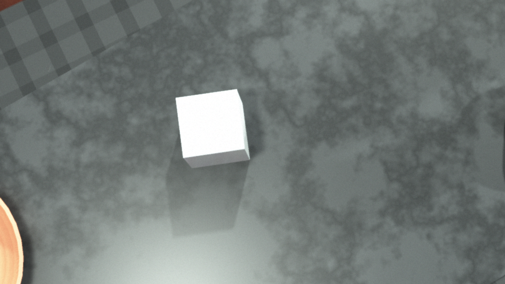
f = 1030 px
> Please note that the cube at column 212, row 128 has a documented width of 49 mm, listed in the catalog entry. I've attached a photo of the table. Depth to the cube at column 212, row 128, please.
776 mm.
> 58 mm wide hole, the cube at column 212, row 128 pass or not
Yes.
